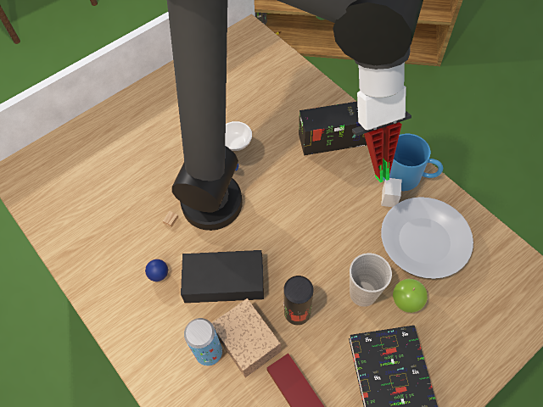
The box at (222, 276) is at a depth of 1064 millimetres.
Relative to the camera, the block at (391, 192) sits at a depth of 1149 millimetres.
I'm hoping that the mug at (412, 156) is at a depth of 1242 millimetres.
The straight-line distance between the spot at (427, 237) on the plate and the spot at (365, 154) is 247 millimetres.
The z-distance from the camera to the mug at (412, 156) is 1226 millimetres.
